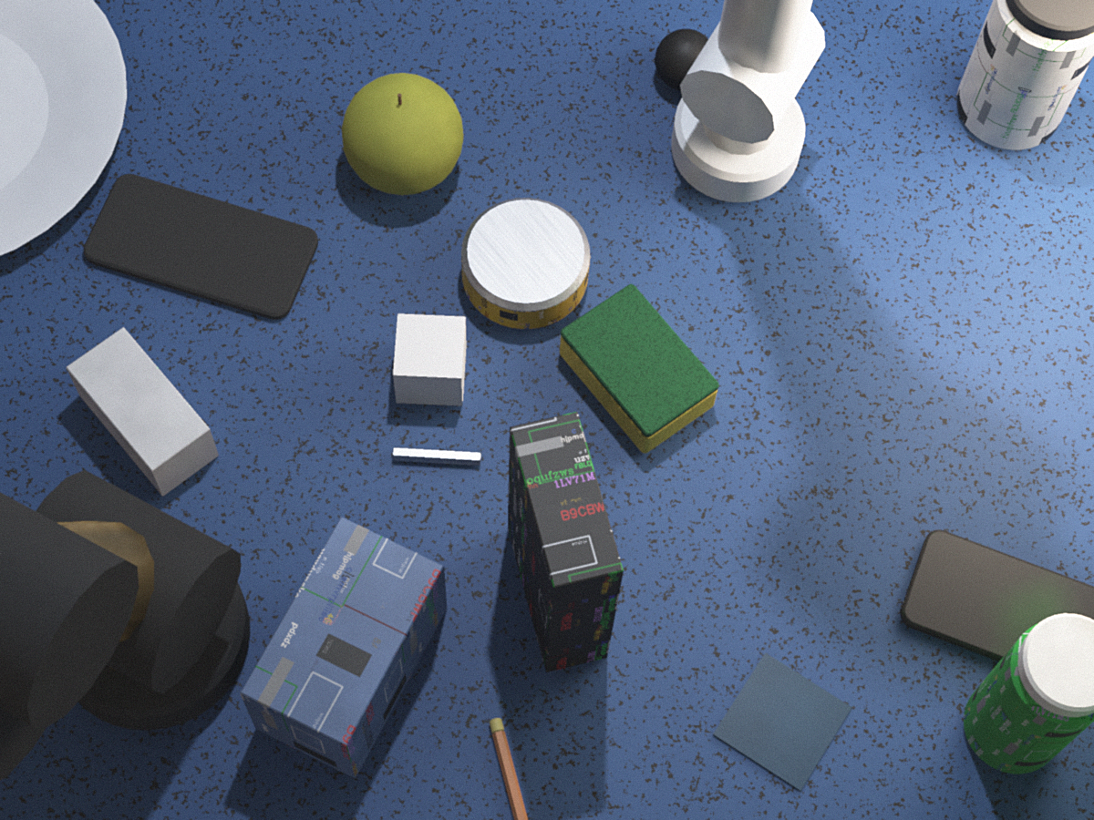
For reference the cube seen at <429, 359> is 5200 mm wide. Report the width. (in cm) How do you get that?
5200 mm can't be right, so I'll go by the picture.
Depth ≈ 122.3 cm
Endpoints: (394, 358), (464, 361)
Size in the image = √((464 - 394)² + (361 - 358)²) = 70 px
Focal length ≈ 1930 px
Physical size = depth · size in the image / focal length = 122.3 · 70 / 1930 = 4.4 cm
